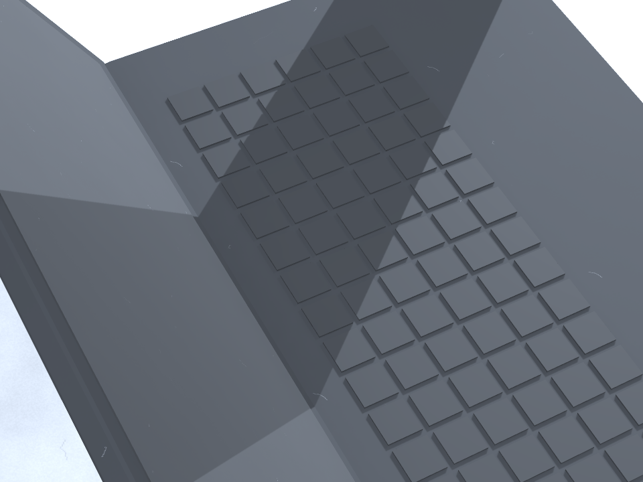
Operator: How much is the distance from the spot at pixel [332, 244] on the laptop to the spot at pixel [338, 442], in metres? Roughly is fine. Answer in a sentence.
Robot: My estimate is 0.1m.
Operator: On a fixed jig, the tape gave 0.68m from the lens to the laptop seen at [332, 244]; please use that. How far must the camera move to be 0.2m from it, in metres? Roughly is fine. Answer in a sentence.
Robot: It works out to 0.48m.
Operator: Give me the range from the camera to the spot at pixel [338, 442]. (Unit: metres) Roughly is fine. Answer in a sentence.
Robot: It's 0.62m away.
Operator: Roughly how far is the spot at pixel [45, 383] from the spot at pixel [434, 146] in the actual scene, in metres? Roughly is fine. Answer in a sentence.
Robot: It comes to 0.22m.
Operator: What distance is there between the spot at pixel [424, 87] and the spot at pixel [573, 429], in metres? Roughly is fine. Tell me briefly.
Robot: 0.21m
